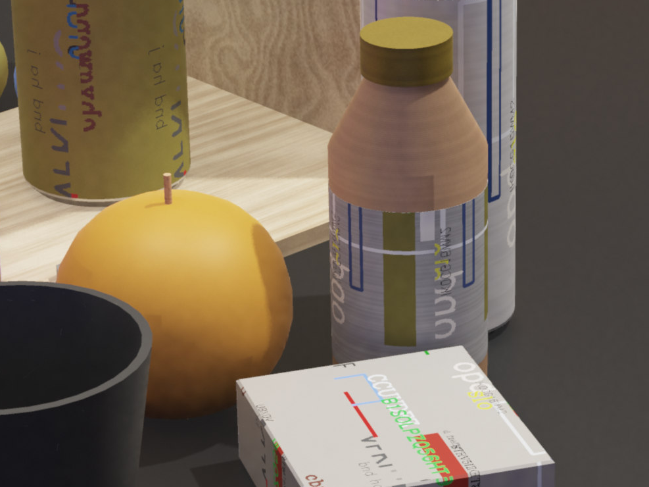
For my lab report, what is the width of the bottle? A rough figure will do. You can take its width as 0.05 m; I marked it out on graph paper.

From what you told me, 0.05 m.

